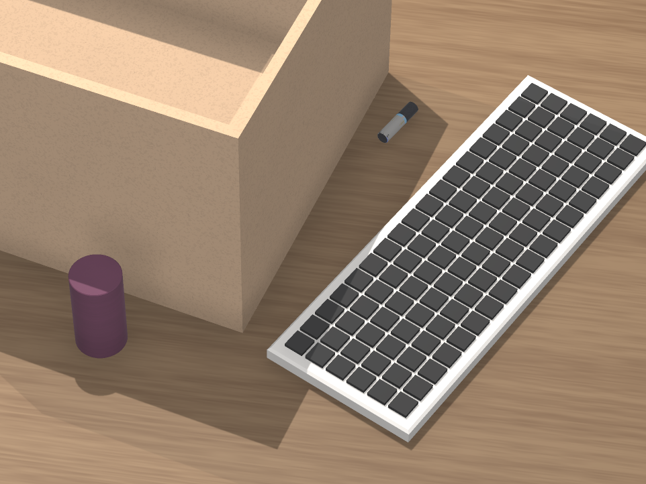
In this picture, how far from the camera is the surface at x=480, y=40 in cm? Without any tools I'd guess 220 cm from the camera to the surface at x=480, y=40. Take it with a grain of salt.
203
